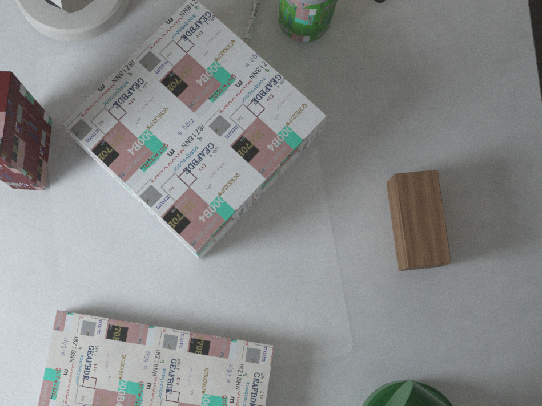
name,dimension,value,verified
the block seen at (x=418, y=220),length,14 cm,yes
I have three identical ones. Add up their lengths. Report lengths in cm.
Going by the figure you gave, it's 42 centimeters.
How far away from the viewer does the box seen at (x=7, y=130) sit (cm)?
Seen from the camera, the box seen at (x=7, y=130) lies at a depth of 104.7 centimeters.
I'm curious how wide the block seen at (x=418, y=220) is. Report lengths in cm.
Measured across, the block seen at (x=418, y=220) comes to 7.8 centimeters.
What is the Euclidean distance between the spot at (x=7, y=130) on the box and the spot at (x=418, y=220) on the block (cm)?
In the real scene, the spot at (x=7, y=130) on the box and the spot at (x=418, y=220) on the block are separated by 58.6 centimeters, point to point.
